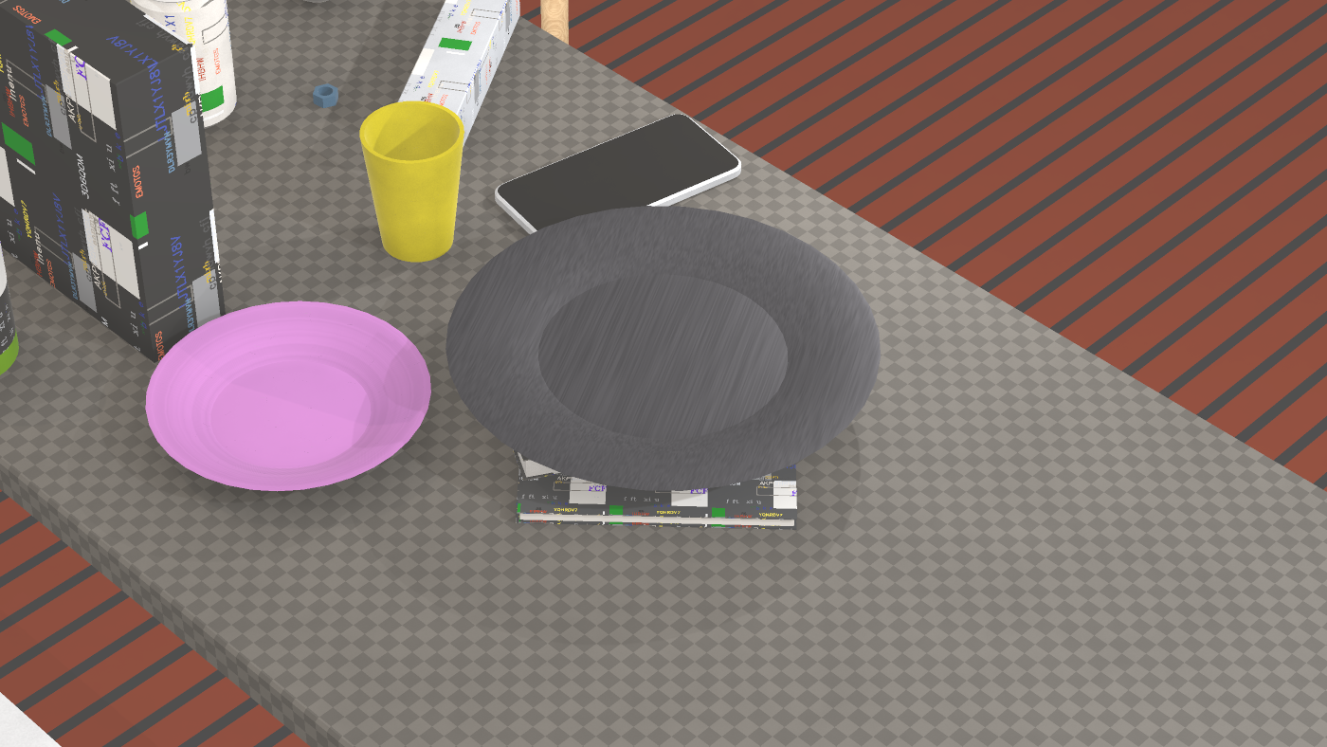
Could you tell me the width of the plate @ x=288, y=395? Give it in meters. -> 0.17 metres.
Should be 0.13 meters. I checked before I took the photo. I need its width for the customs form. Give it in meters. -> 0.13 metres.
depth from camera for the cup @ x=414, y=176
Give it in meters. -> 1.35 metres.
